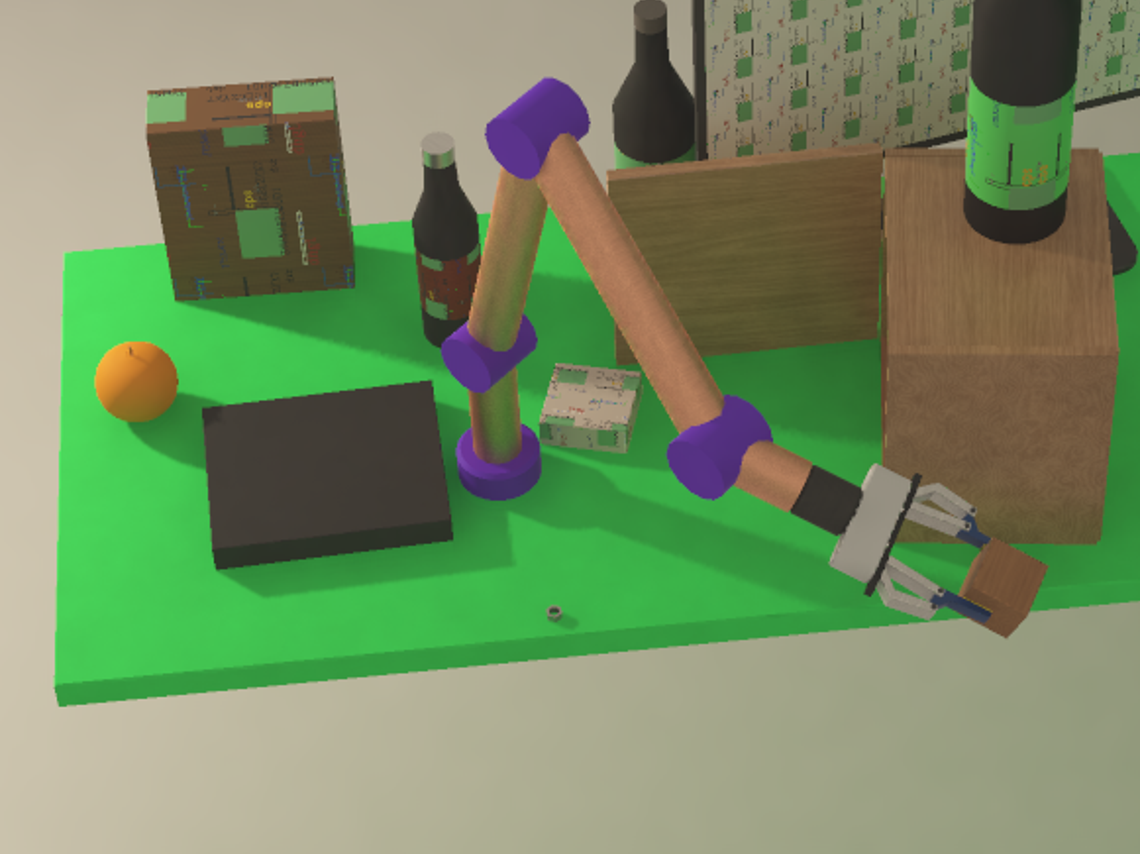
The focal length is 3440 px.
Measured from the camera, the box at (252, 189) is 3.17 m away.
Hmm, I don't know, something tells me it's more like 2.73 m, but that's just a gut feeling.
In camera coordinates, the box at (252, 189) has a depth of 3.17 m.
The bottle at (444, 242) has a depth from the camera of 3.11 m.
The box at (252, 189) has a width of 0.17 m.
